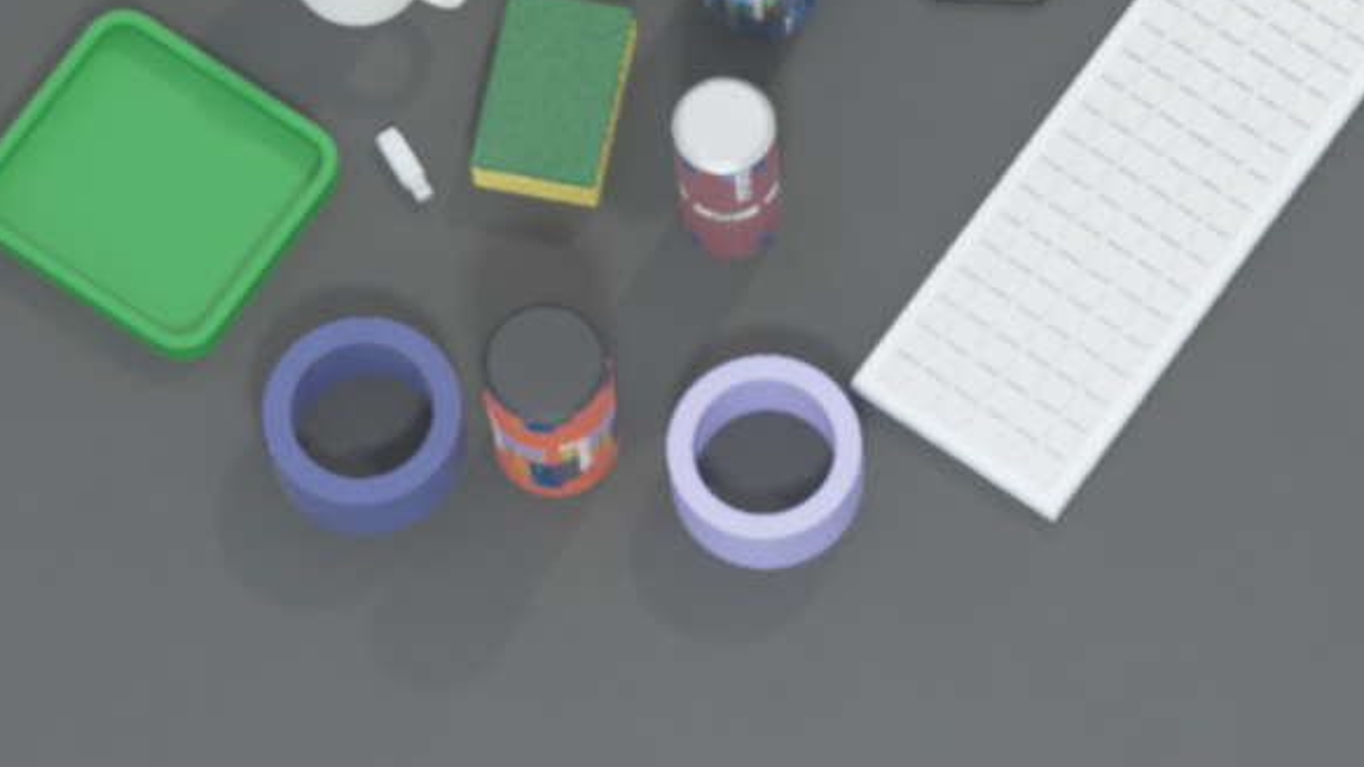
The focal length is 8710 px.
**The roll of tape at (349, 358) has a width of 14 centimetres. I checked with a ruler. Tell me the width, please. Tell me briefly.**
14 centimetres wide.

